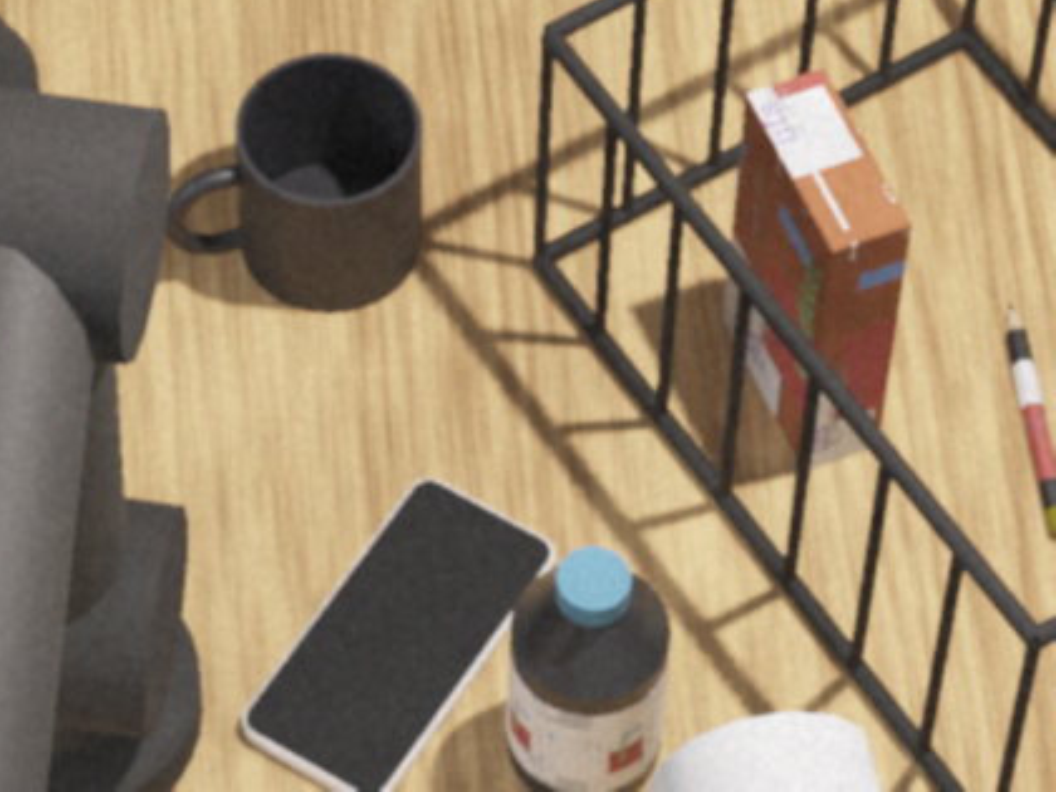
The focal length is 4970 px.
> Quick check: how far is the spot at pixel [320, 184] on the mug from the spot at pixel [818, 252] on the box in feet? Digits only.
1
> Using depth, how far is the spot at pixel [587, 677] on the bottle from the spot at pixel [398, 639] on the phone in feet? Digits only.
0.5
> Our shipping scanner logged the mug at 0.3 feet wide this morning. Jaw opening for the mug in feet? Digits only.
0.3
